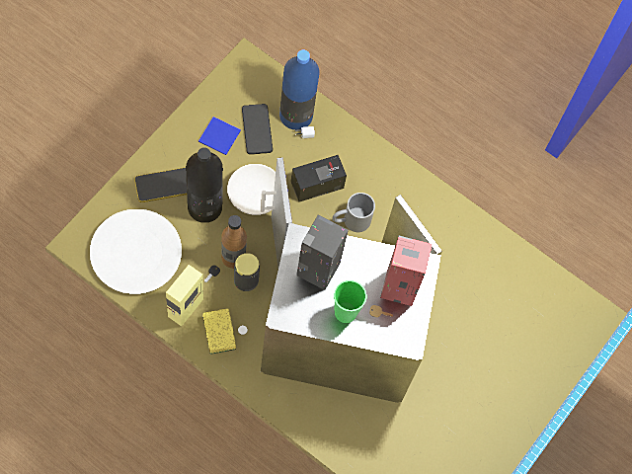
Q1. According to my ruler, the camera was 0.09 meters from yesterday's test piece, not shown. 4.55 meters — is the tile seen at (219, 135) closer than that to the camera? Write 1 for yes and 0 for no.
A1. 1

